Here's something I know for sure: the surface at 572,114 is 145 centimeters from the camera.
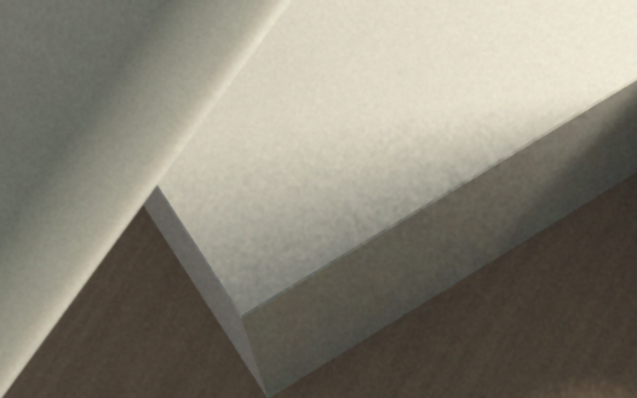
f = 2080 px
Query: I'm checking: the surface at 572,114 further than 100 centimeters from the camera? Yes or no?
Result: yes
